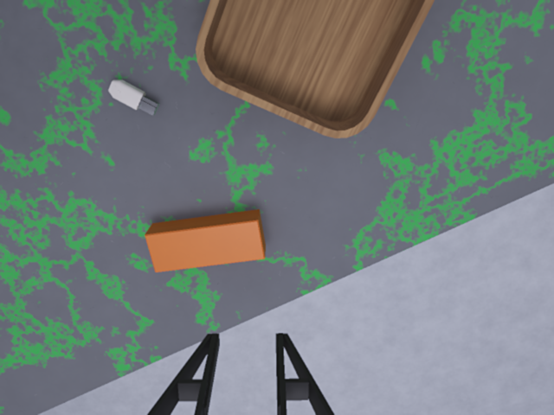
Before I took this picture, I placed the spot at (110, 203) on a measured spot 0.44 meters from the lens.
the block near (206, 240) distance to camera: 0.42 meters
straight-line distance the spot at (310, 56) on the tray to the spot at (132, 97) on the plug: 0.16 meters
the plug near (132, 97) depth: 0.39 meters
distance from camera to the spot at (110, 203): 0.44 meters
